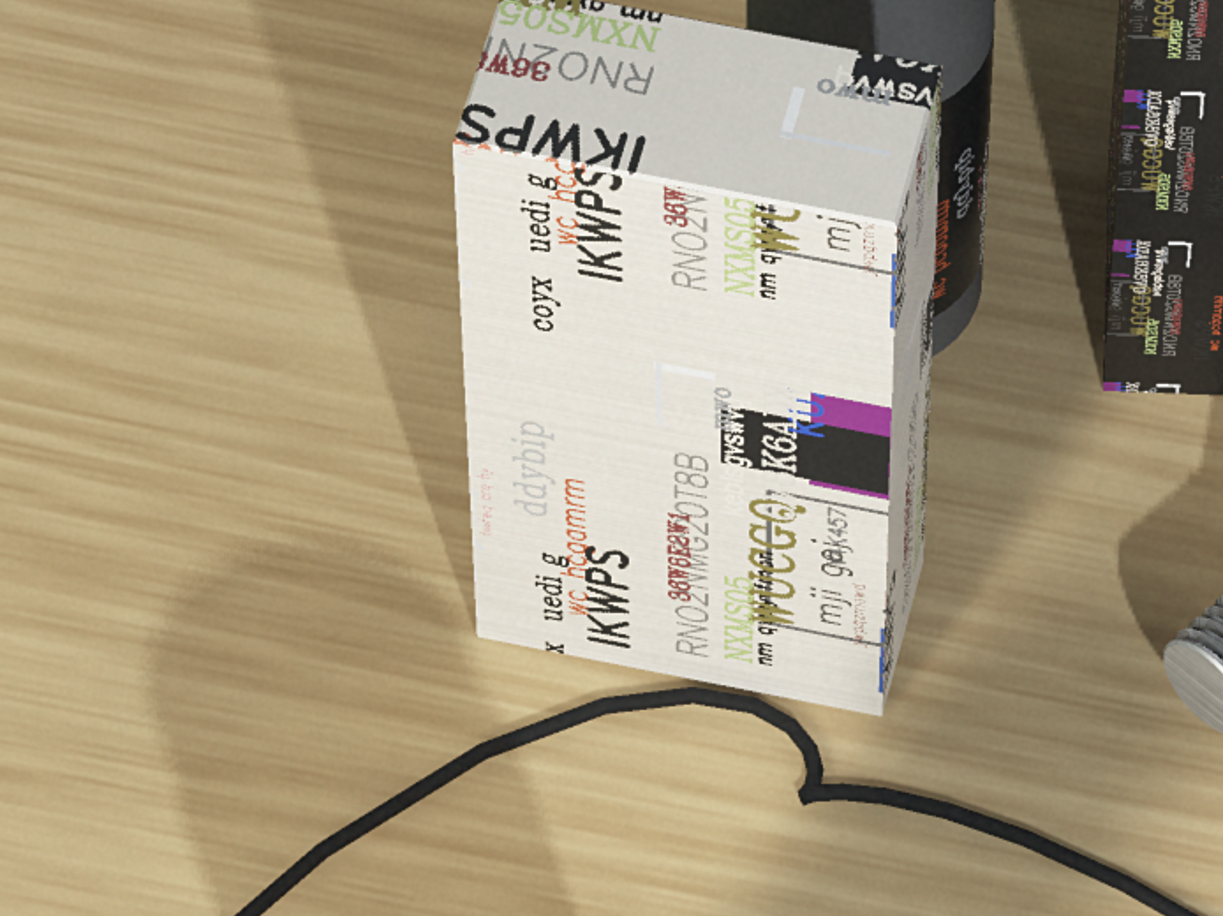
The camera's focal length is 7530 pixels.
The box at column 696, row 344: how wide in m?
about 0.1 m
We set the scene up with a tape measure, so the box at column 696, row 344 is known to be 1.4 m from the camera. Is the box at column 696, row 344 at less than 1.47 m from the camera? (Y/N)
Y
